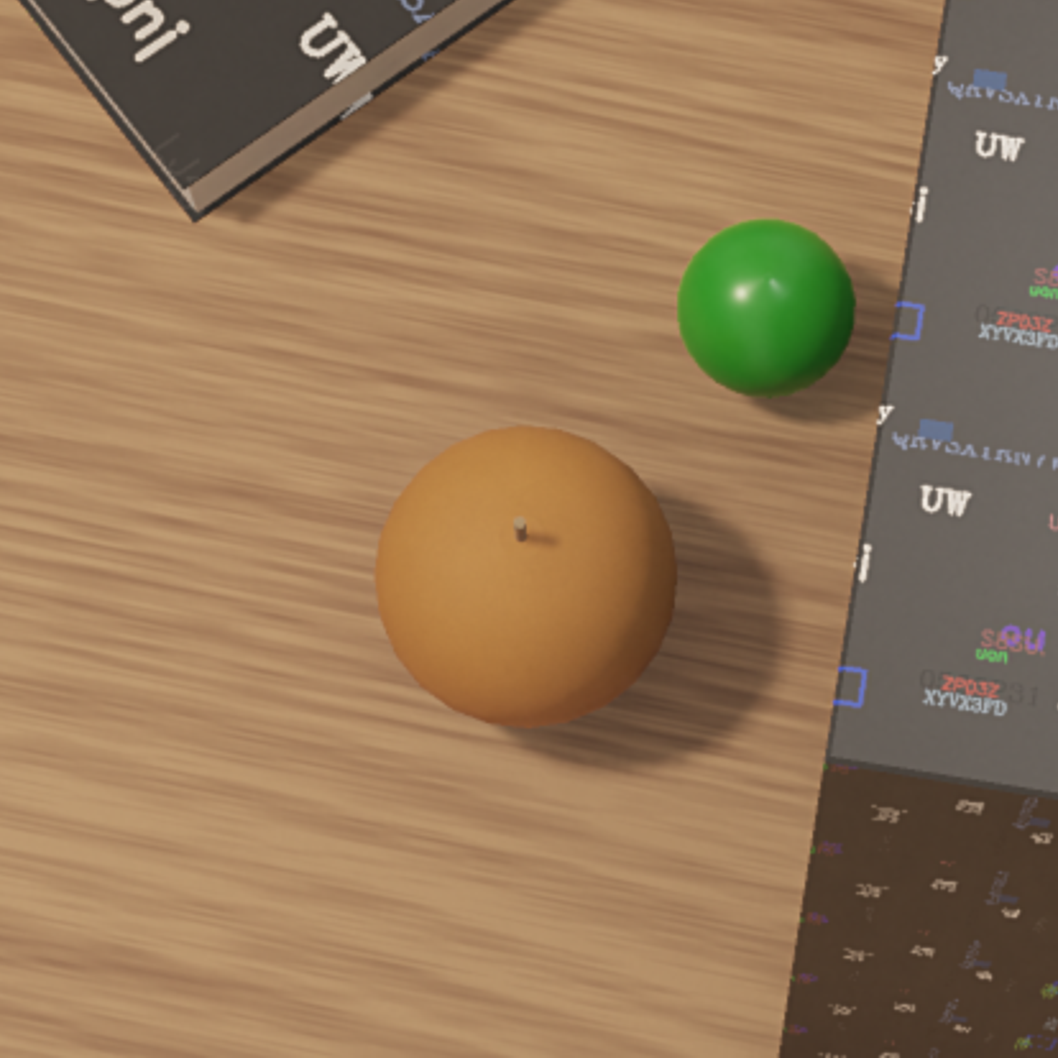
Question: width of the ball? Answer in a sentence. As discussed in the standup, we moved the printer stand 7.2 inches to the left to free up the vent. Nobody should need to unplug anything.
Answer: Measured across, the ball comes to 1.5 inches.

